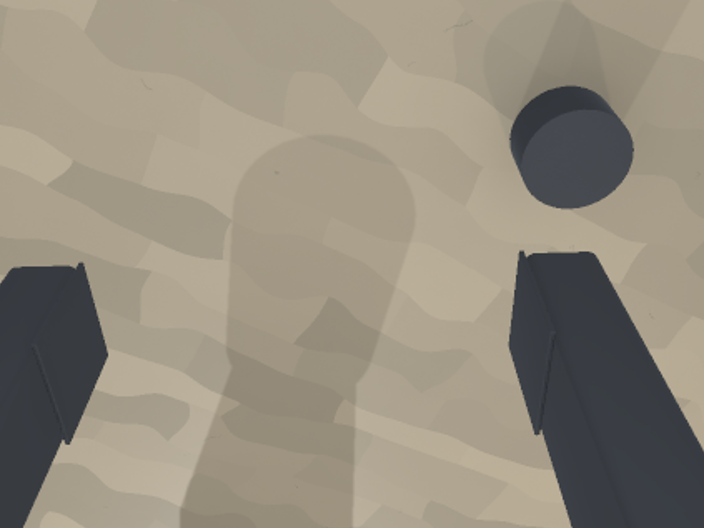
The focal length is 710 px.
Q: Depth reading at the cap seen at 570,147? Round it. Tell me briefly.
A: It's roughly 21cm from the lens.
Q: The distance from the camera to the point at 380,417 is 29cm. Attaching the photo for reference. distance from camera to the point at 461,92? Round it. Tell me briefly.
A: 21cm from the camera.
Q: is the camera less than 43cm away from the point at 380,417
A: Yes.
